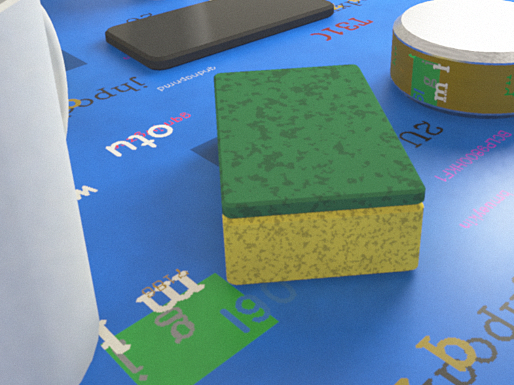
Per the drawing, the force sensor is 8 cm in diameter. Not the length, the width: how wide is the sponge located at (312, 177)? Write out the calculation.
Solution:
Distance from the camera ≈ 22.0 cm
Opposite edges: (220, 179), (413, 166)
Span in the image = √((413 - 220)² + (179 - 166)²) = 193 px
Focal length ≈ 660 px
True span = distance from the camera · span in the image / focal length = 22.0 · 193 / 660 = 6.4 cm
